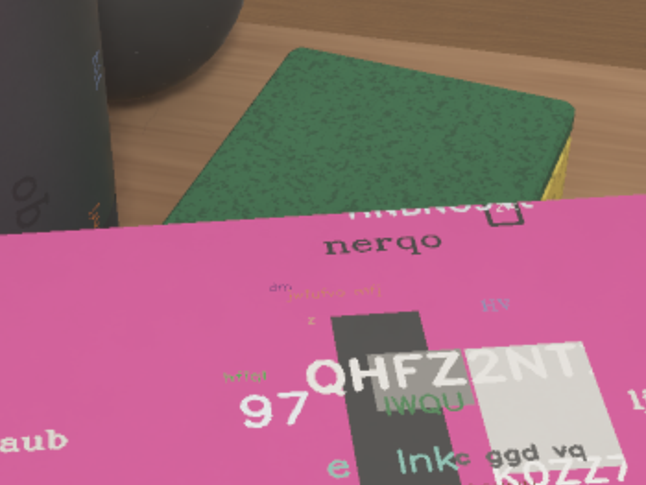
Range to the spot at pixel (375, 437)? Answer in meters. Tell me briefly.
About 0.168 m from the camera.

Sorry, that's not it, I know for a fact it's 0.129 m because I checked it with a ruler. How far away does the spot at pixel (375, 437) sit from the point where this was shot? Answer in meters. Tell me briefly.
The depth is 0.129 m.

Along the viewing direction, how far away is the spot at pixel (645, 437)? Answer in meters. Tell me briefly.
0.13 m.

